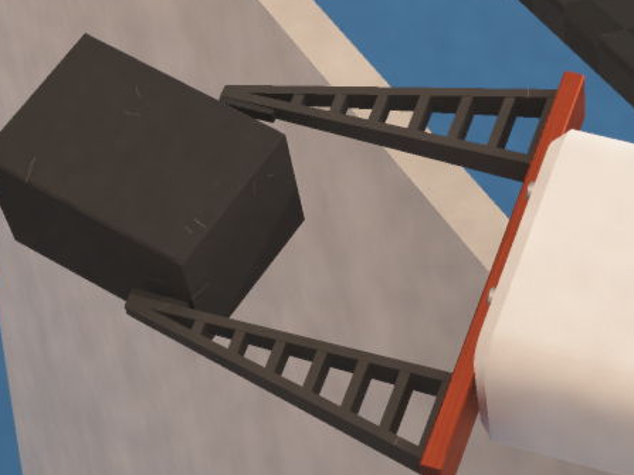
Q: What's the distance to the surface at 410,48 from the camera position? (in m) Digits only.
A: 2.748
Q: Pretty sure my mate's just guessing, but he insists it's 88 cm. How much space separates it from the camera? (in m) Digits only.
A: 2.748
